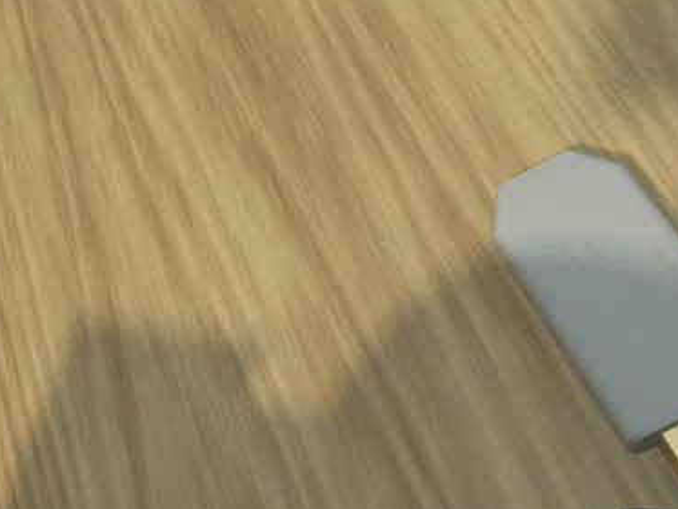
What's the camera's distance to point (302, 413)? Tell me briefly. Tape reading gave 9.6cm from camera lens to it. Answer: That's 9.6cm.
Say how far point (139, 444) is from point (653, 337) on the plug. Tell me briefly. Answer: I get 5.3cm.
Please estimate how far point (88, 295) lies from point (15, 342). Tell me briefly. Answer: I get 1cm.
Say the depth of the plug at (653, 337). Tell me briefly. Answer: The depth is 8.5cm.
